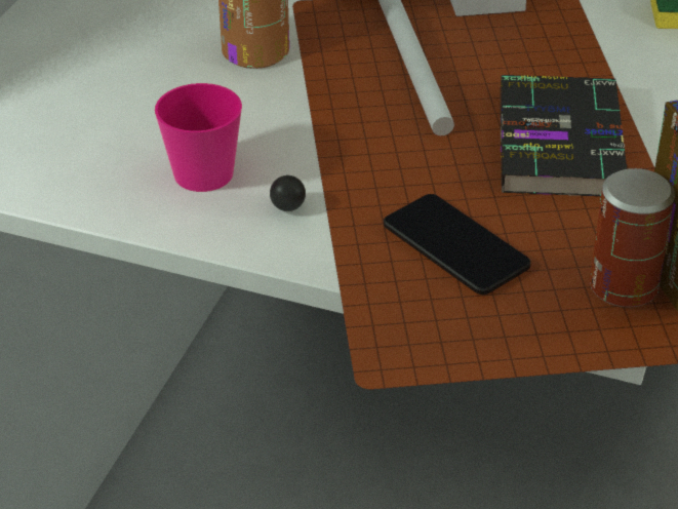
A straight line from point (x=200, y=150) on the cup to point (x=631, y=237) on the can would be 0.45 metres long.
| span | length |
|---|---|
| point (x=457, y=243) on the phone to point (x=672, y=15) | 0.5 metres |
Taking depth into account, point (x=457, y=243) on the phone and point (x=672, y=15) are 0.5 metres apart.
